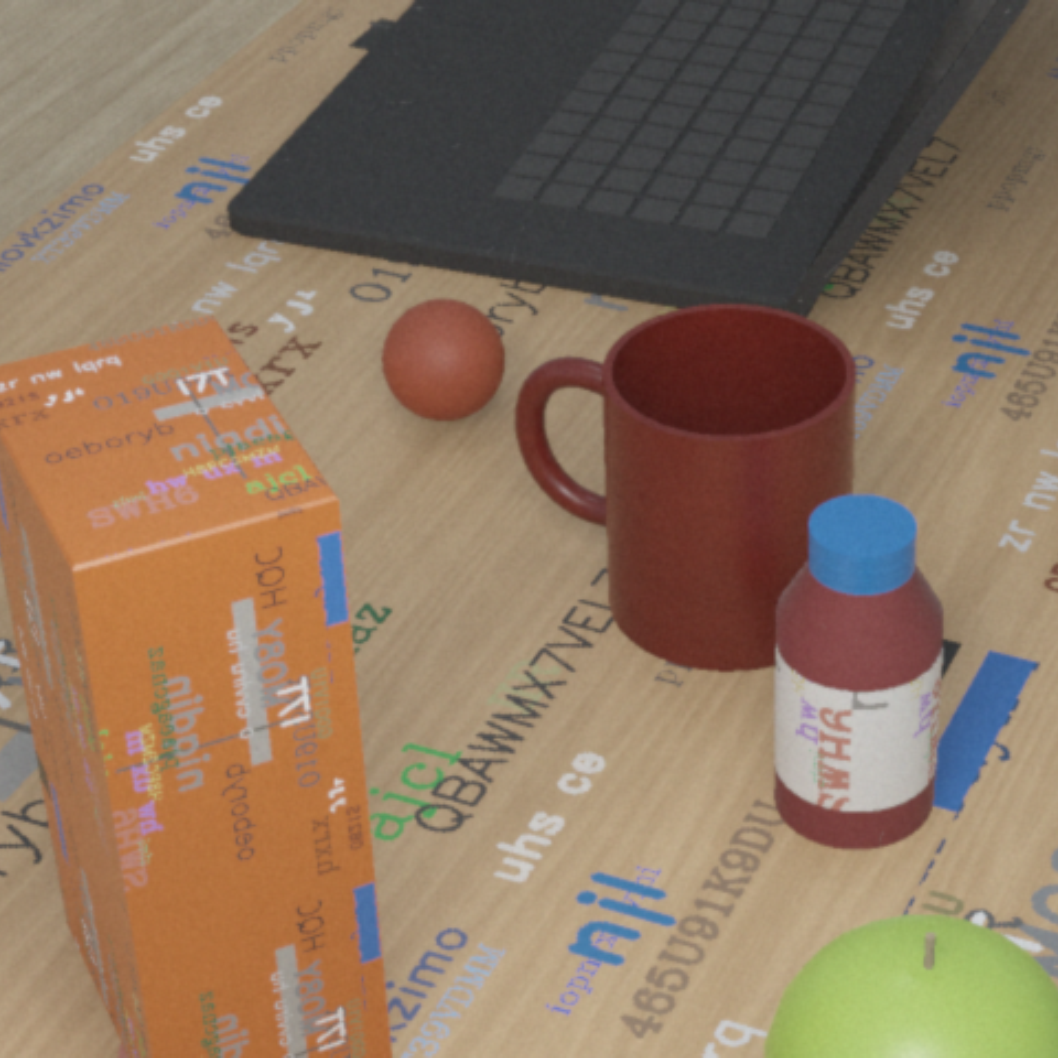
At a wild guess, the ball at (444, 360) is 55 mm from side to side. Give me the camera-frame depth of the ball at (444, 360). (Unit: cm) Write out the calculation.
Real size ≈ 4.1 cm
Edges: (382, 359), (503, 359)
Size in the image = 503 - 382 = 121 px
Focal length ≈ 2890 px
Distance = focal length · real size / size in the image = 2890 · 4.1 / 121 = 97.9 cm
